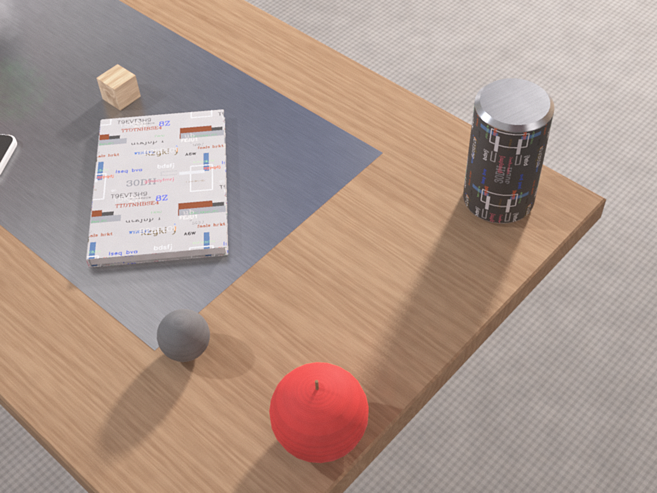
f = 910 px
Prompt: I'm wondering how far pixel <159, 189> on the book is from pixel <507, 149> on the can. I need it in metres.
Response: 0.325 m.

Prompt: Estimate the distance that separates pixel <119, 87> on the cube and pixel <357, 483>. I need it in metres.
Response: 0.824 m.

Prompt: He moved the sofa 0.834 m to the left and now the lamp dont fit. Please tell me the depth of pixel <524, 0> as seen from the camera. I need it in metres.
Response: 2.293 m.

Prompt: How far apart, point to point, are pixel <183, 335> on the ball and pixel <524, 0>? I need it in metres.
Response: 1.827 m.

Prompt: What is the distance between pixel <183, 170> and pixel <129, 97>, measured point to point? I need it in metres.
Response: 0.13 m.

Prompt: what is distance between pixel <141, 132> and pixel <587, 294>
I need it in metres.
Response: 1.069 m.

